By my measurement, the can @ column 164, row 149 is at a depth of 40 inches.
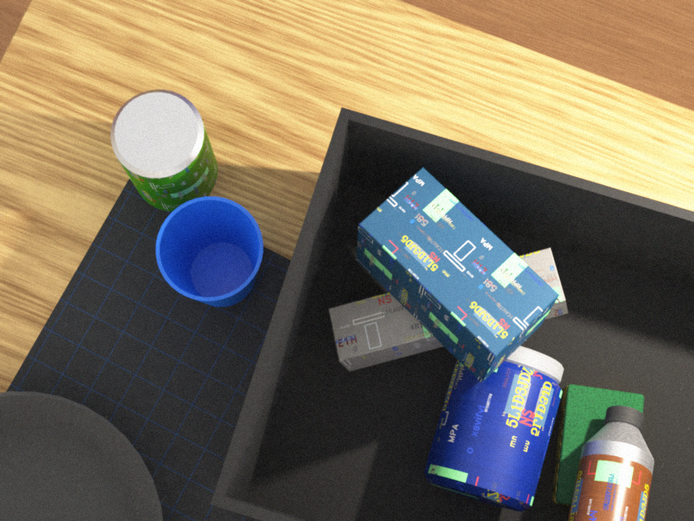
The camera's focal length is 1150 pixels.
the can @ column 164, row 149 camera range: 40 inches
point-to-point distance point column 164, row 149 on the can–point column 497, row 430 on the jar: 15 inches
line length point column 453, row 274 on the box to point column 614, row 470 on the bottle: 9 inches
